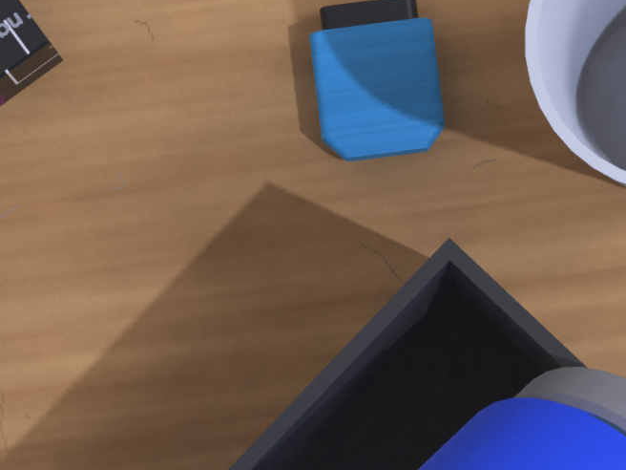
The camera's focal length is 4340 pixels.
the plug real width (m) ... 0.032
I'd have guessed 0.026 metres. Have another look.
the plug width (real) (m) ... 0.032
